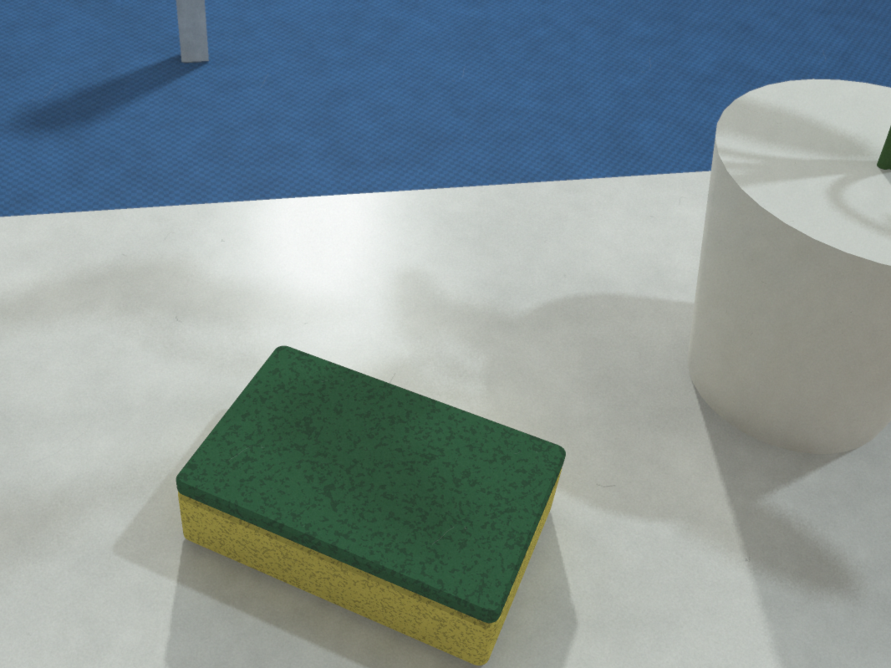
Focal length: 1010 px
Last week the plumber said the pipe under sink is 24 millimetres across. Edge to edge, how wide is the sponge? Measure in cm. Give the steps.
Depth: about 32.6 cm
Edge pixels: (320, 597), (406, 389)
Size in pixels = sqrt((406 - 320)^2 + (597 - 389)^2) = 225 px
Actual size = depth * size in pixels / focal length = 32.6 * 225 / 1010 = 7.3 cm
